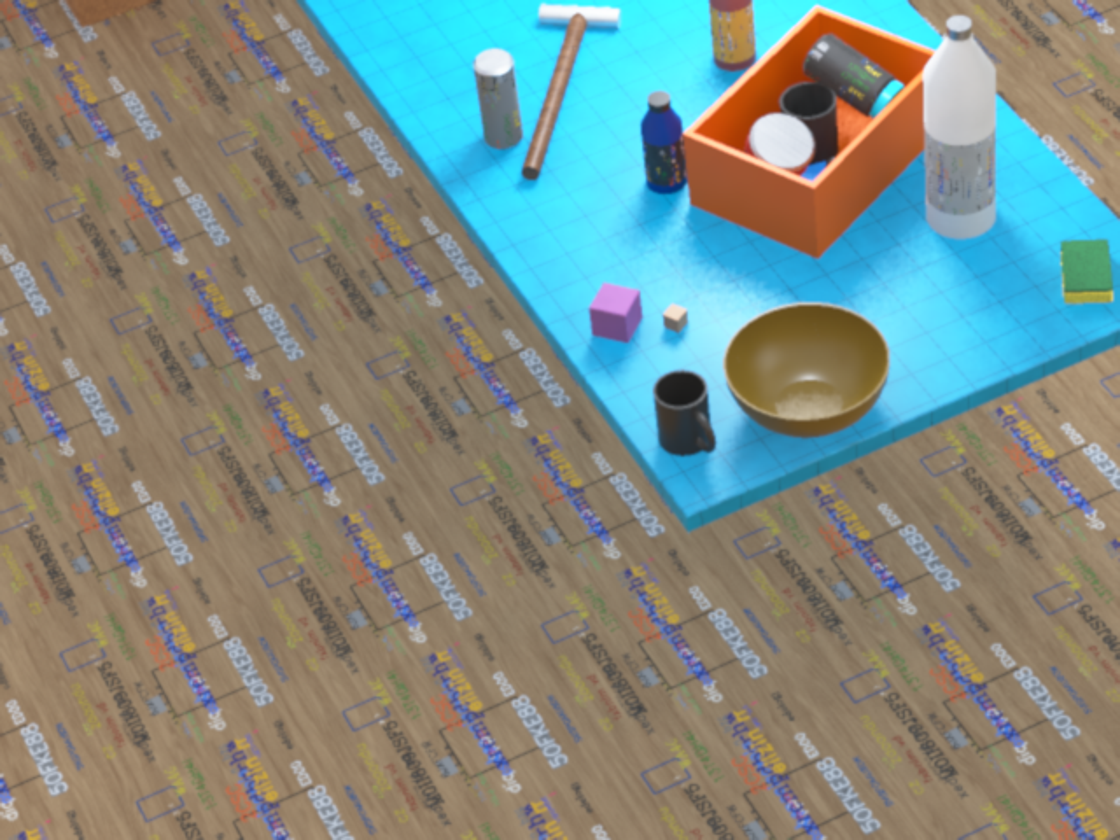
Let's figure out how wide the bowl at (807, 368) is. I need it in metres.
about 0.2 meters
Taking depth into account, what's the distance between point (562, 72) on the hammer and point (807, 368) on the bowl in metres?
about 0.65 meters
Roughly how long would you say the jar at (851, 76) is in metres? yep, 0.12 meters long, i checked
0.12 meters
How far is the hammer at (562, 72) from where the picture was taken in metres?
about 4.32 meters
